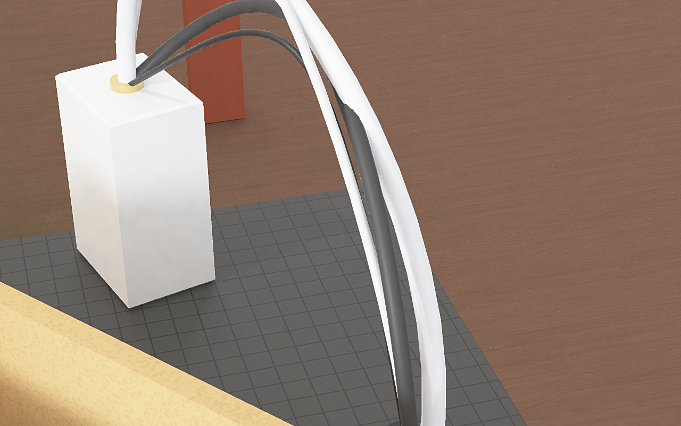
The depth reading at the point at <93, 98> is 0.865 metres.
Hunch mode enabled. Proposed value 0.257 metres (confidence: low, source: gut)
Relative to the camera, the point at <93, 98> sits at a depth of 0.865 metres.
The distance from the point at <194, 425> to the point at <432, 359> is 0.114 metres.
